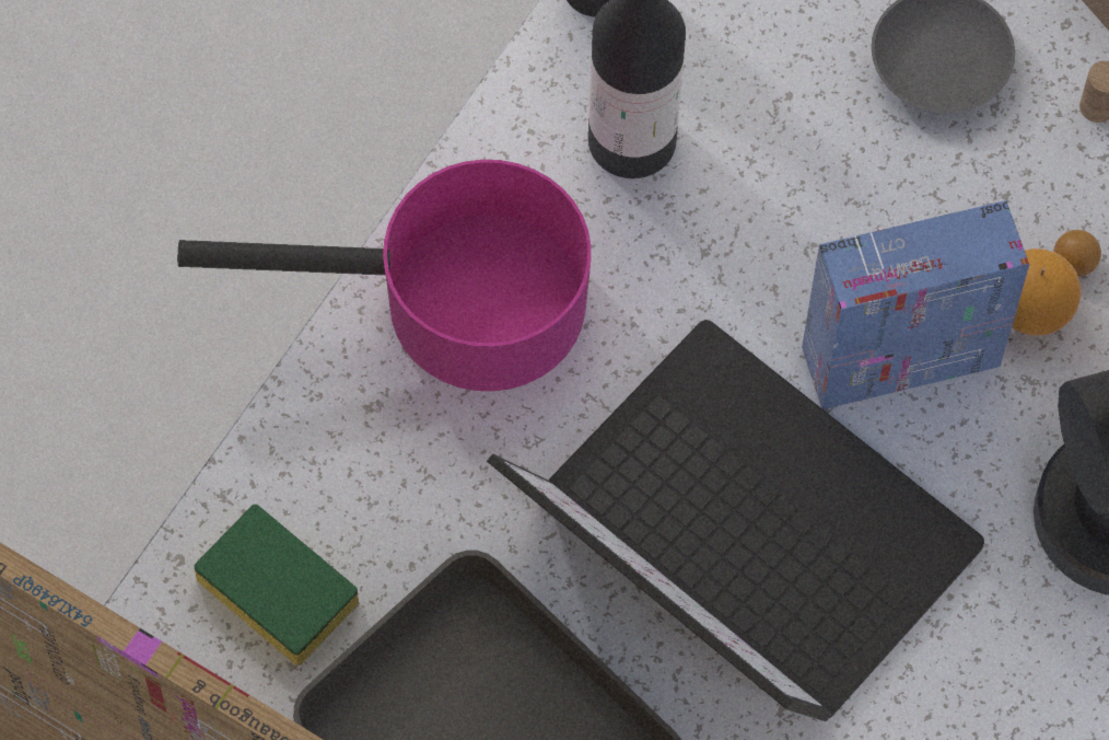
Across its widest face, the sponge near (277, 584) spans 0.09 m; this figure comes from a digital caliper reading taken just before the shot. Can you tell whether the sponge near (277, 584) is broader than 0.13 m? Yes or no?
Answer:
no
